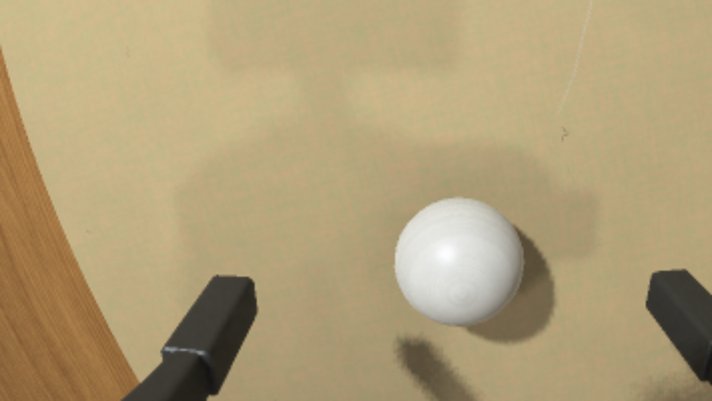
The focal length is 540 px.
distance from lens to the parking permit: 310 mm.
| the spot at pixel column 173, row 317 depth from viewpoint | 212 mm |
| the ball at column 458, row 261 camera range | 145 mm |
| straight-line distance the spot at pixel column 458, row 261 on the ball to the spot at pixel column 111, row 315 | 157 mm |
